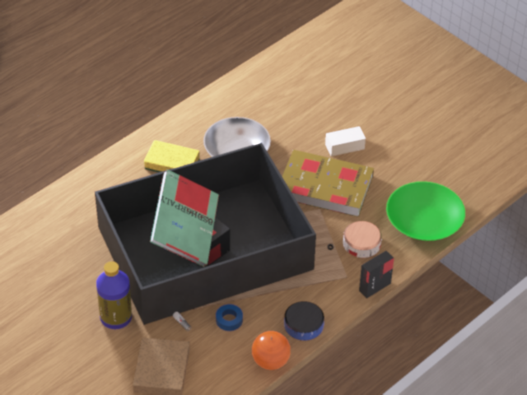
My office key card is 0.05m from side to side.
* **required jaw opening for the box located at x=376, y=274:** 0.08m.
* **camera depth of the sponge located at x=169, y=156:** 3.47m.
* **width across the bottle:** 0.07m.
